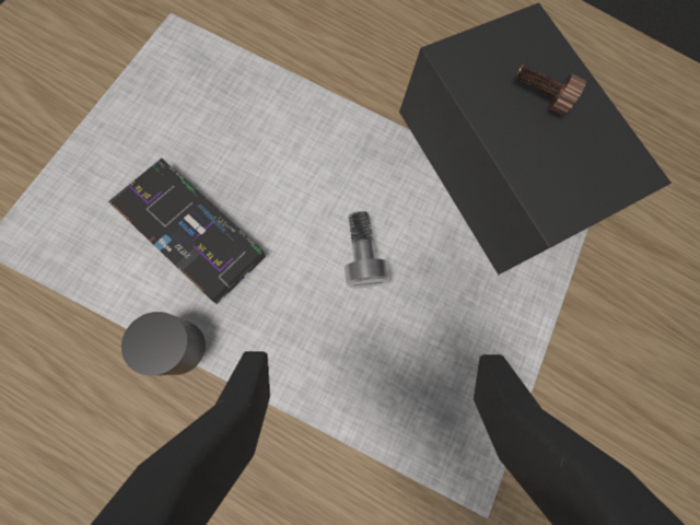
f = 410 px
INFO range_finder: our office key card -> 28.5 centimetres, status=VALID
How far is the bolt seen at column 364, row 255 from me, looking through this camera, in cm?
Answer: 35.1 centimetres
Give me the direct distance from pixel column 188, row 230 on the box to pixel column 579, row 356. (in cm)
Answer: 36.5 centimetres
